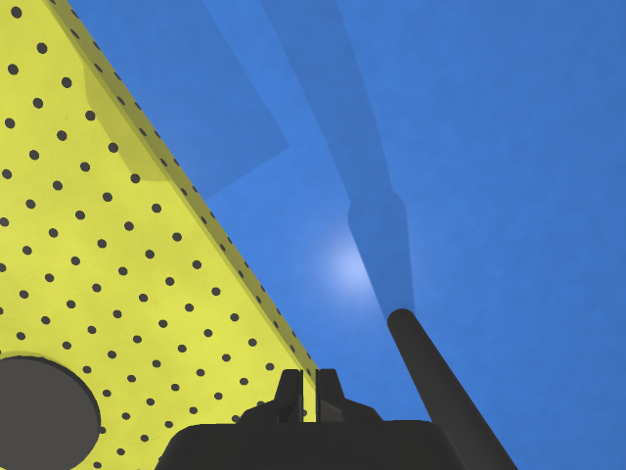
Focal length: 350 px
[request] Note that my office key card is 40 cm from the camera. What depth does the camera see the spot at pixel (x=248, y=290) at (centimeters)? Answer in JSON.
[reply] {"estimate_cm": 21.5}
